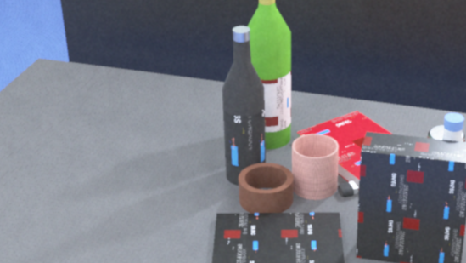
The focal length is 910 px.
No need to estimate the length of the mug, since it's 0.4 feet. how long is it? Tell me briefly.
The span of the mug along its longest direction is 0.4 feet.
